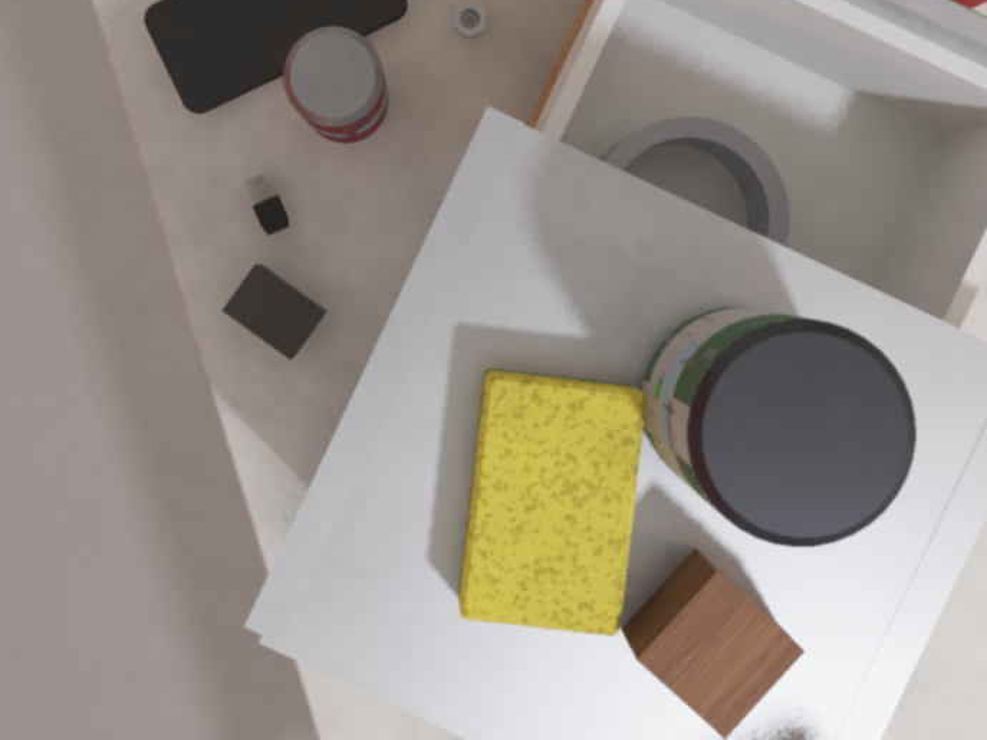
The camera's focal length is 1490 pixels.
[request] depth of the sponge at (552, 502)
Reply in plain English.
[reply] Depth: 55.9 centimeters.
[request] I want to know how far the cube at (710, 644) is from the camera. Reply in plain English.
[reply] The depth is 54.5 centimeters.
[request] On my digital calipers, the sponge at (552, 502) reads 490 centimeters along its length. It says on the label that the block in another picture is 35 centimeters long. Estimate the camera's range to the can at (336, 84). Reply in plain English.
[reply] Somewhere near 78.7 centimeters.
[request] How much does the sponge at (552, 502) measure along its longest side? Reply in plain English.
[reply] About 9.4 centimeters, going by the photo. Is 490 centimeters a typo?
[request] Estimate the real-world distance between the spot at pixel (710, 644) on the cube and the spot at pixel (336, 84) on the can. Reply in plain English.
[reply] 37 centimeters or so.
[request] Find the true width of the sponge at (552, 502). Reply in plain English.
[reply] It measures about 6.1 centimeters.
